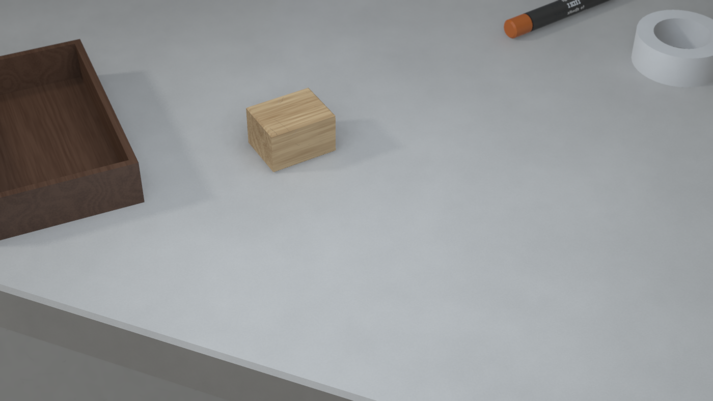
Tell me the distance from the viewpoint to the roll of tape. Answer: That's 632 mm.
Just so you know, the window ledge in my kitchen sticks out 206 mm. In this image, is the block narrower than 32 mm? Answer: Nope
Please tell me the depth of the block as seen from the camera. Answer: About 571 mm.
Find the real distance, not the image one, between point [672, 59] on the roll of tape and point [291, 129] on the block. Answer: The distance is about 217 mm.
